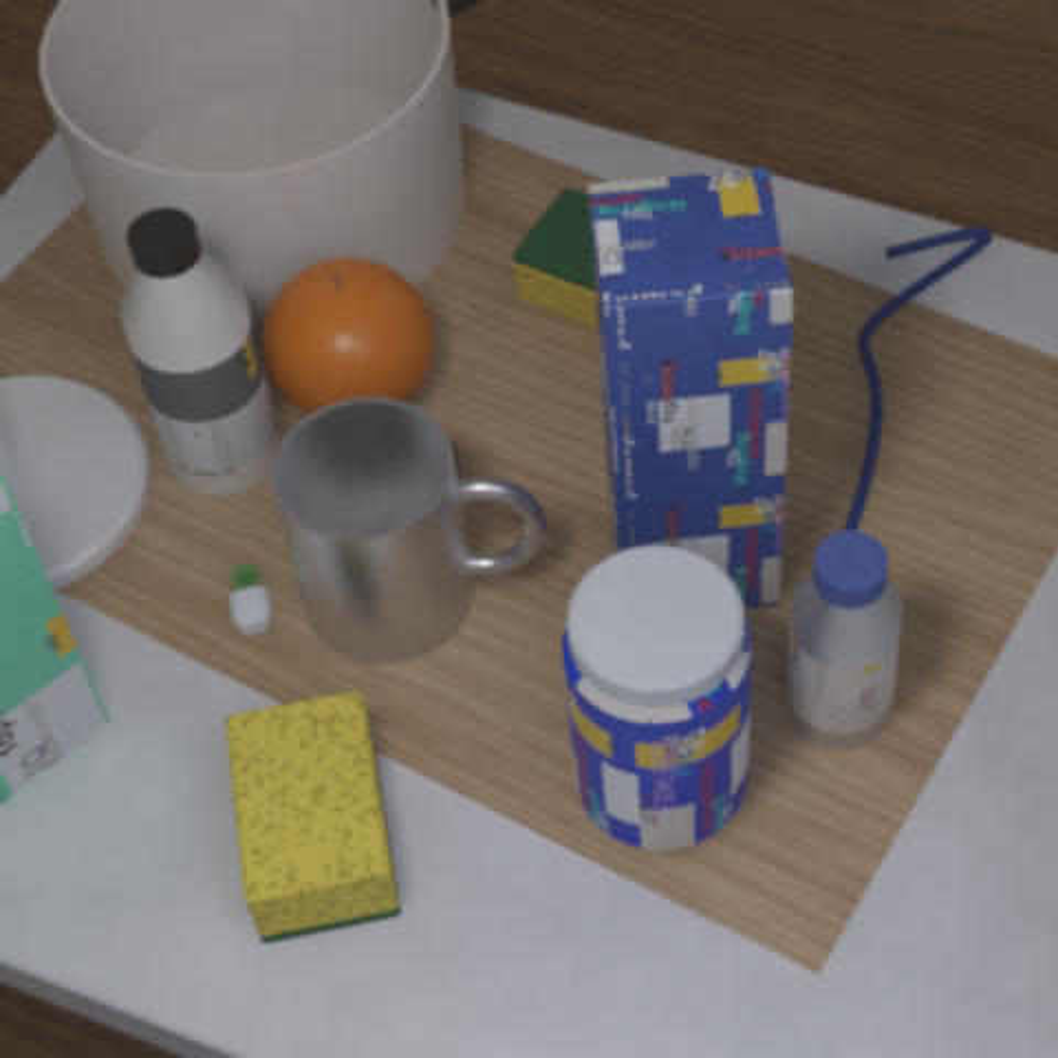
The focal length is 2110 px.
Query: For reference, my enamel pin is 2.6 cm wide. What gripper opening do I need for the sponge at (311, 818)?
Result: around 5.9 cm
